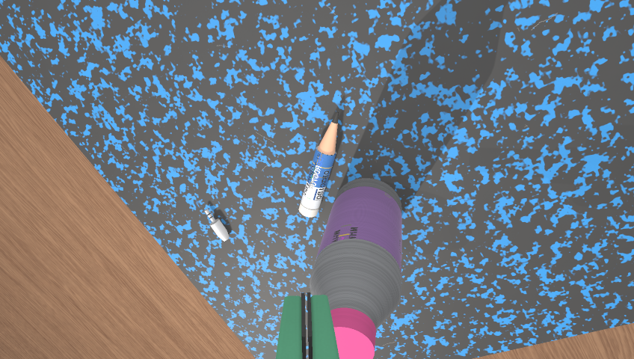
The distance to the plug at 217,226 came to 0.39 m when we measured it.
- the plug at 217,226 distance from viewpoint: 0.39 m
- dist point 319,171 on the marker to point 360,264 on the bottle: 0.11 m
